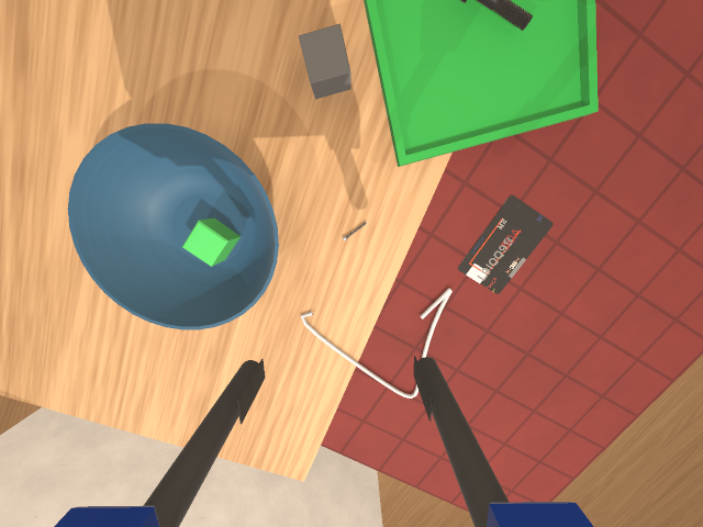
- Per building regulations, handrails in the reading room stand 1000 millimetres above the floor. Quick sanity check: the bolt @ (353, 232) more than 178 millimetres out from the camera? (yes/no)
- Yes.
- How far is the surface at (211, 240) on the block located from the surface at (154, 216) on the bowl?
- A string stretched from the surface at (211, 240) on the block to the surface at (154, 216) on the bowl would measure 70 millimetres.
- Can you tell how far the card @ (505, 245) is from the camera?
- The card @ (505, 245) is at a depth of 251 millimetres.
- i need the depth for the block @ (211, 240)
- The block @ (211, 240) is at a depth of 215 millimetres.
